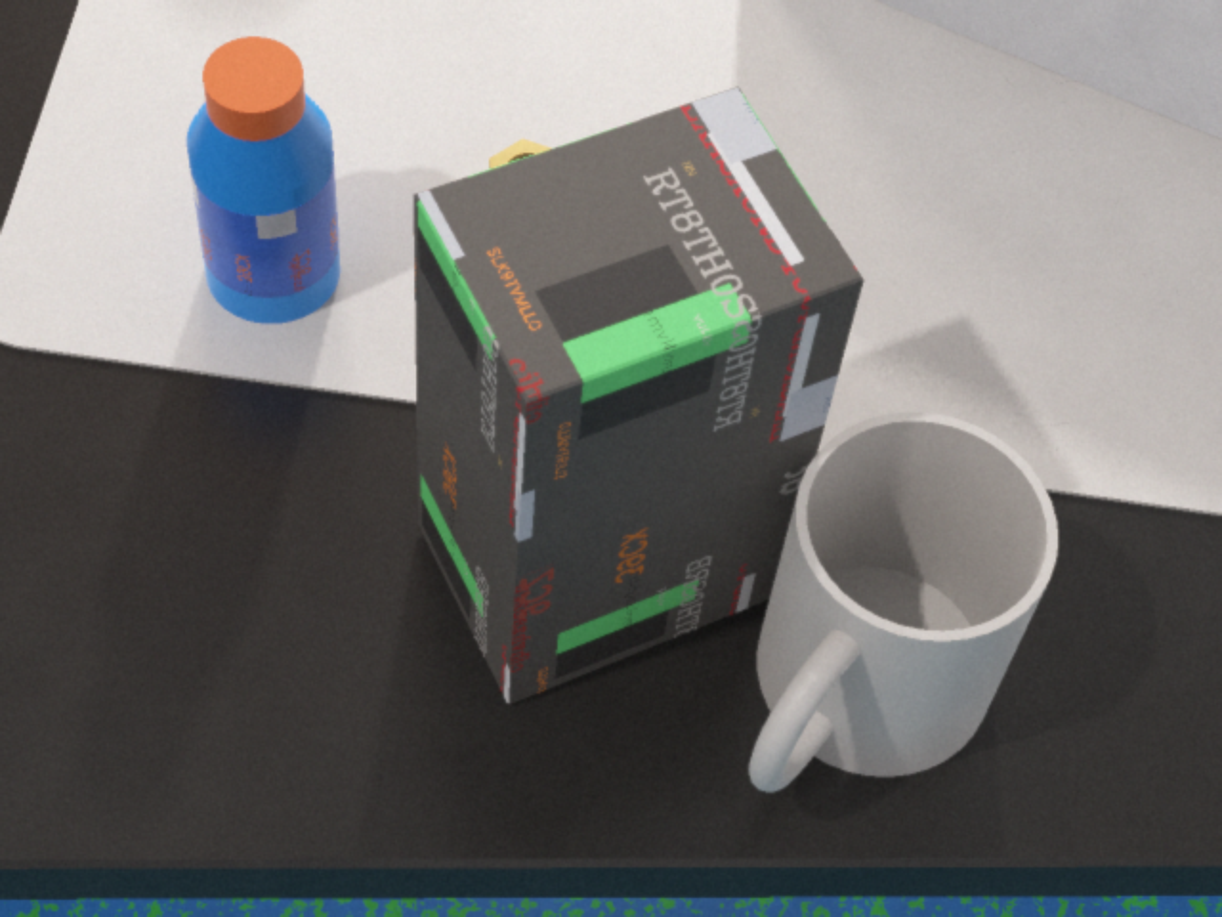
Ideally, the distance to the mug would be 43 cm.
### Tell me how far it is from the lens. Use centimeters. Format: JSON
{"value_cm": 70.4}

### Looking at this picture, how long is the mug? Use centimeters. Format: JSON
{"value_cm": 11.2}

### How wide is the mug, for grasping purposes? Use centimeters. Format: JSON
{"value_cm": 6.9}

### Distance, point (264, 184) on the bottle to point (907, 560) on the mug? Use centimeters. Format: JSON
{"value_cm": 23}

